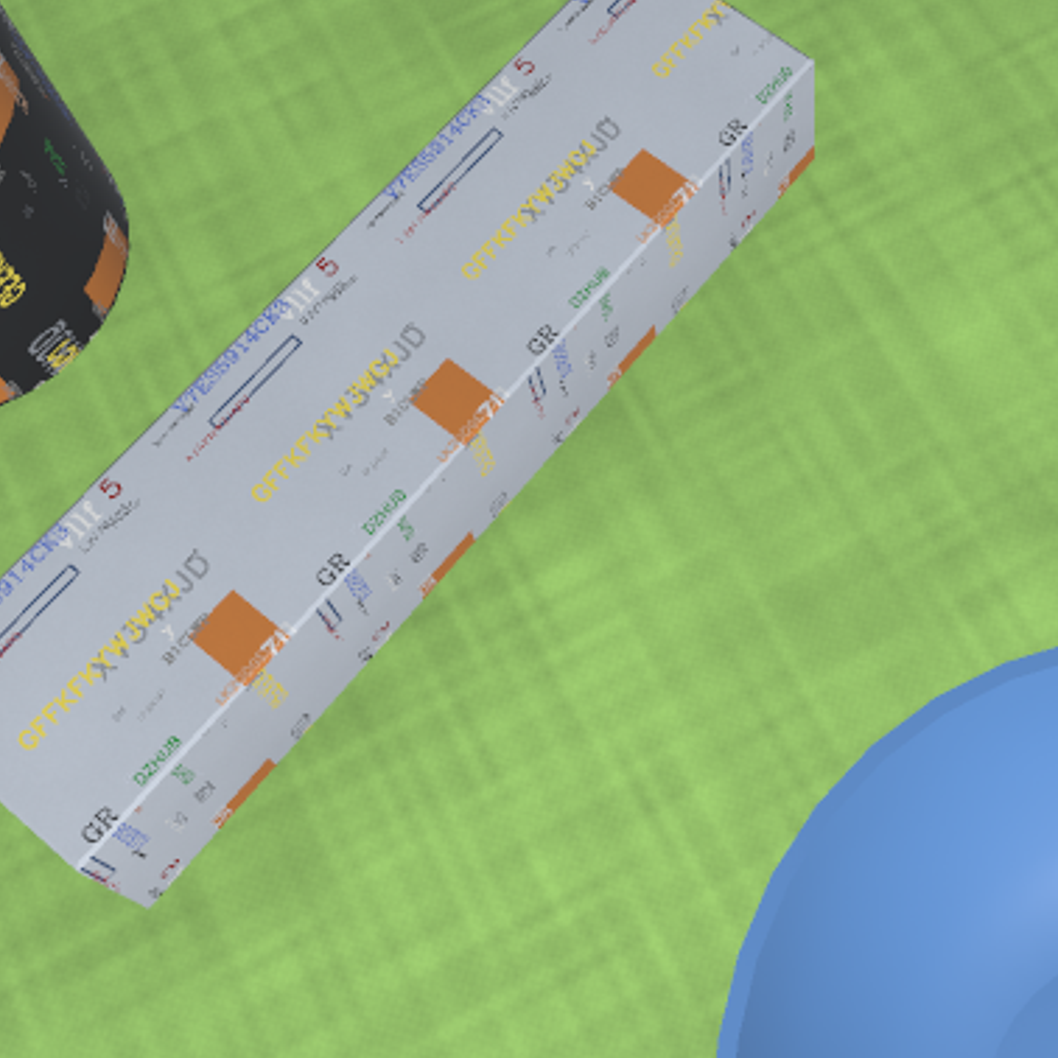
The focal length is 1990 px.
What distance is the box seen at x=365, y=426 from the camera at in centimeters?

35.6

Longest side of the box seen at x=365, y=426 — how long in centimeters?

19.5

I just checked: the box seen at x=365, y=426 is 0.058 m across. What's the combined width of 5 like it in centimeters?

29

